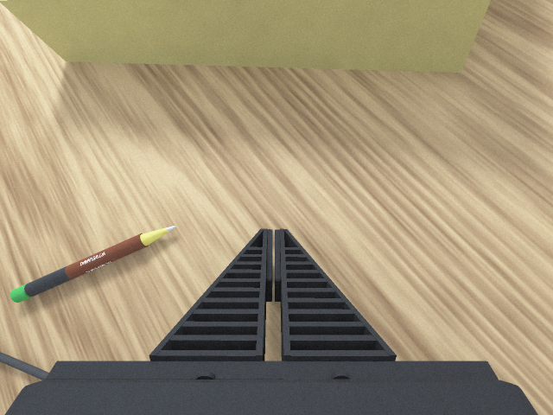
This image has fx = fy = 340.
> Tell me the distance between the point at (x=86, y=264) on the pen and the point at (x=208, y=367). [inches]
About 4.7 inches.
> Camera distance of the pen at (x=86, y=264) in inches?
Looks like 6.9 inches.
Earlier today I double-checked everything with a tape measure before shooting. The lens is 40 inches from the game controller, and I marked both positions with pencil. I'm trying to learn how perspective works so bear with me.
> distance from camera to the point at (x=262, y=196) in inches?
6.8 inches, roughly.
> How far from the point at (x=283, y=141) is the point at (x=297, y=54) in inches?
Around 1.9 inches.
